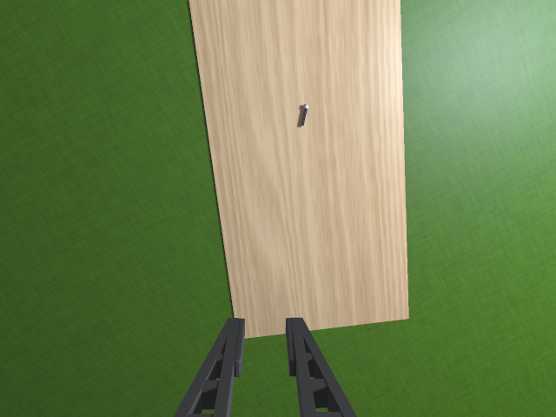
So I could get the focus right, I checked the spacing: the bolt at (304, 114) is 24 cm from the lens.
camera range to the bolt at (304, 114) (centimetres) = 24
